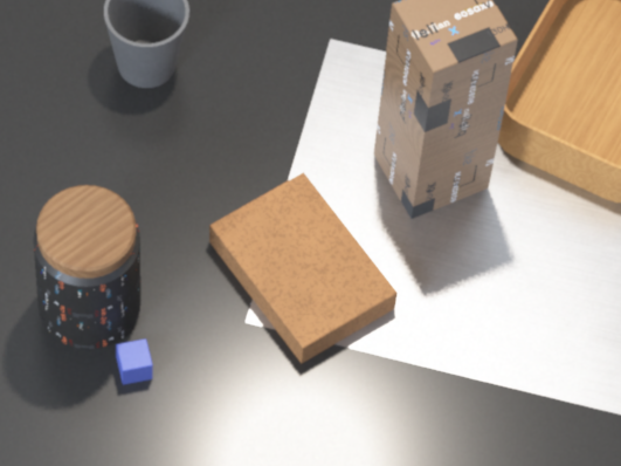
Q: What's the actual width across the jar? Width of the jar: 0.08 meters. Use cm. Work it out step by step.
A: True size = 8.0 cm (from the question)
There's nothing to calculate: the width is 8.0 cm.
